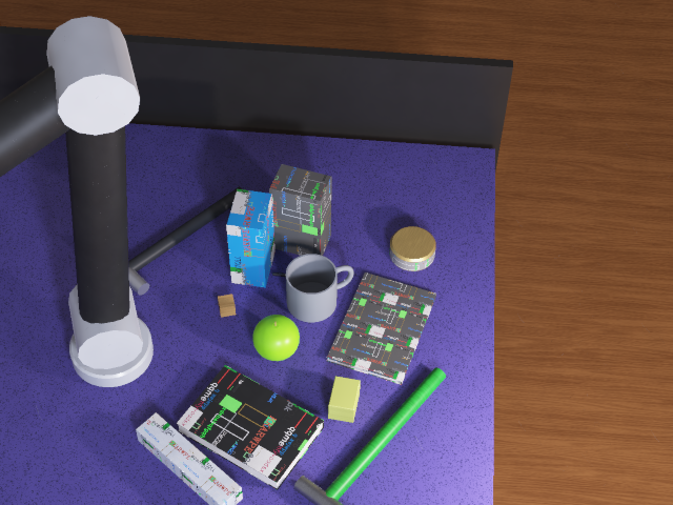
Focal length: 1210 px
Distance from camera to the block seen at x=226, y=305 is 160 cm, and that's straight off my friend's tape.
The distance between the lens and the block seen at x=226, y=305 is 160 cm.
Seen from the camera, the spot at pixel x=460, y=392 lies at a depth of 154 cm.
